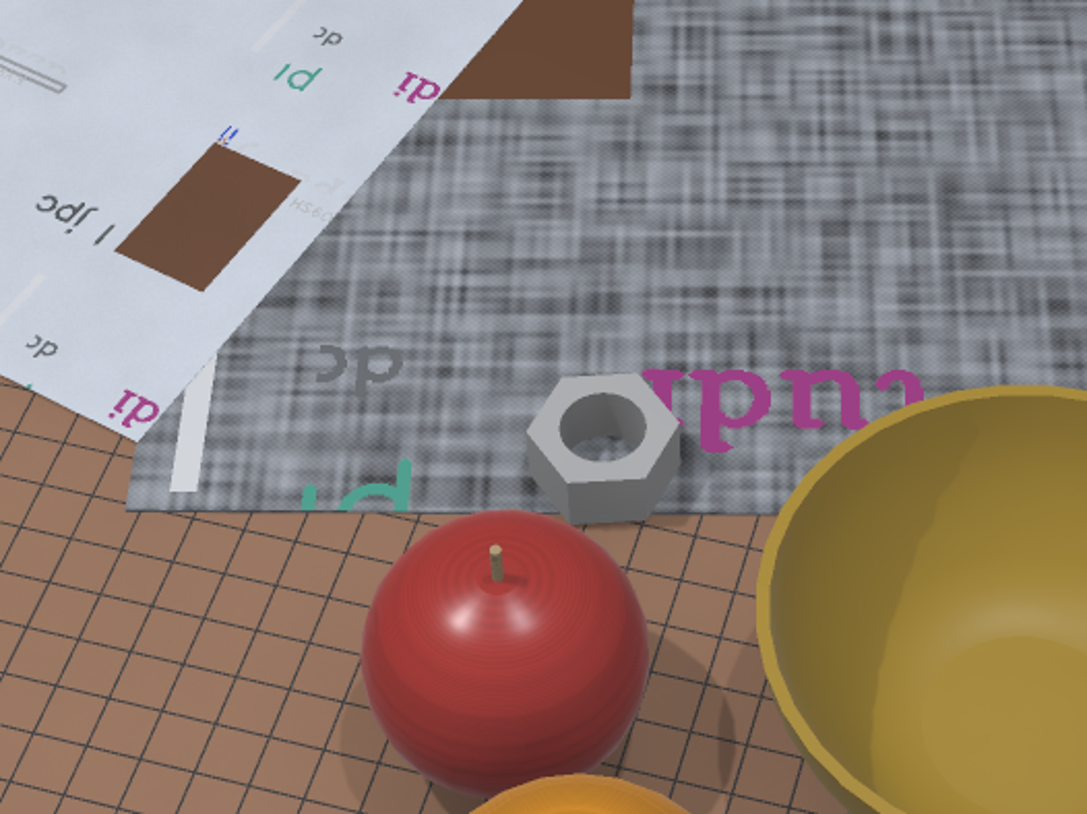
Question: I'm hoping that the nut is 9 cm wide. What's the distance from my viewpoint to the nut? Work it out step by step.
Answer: Real span ≈ 3.6 cm
Opposite edges: (528, 449), (678, 449)
Apparent span = 678 - 528 = 150 px
Focal length ≈ 3040 px
Distance from the camera = focal length × real span / apparent span = 3040 × 3.6 / 150 = 73.0 cm
